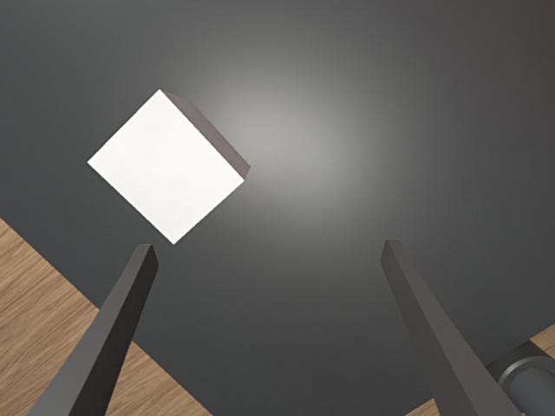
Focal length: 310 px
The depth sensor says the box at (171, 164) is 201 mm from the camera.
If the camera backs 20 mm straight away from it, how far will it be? 221 mm
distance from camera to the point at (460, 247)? approx. 310 mm
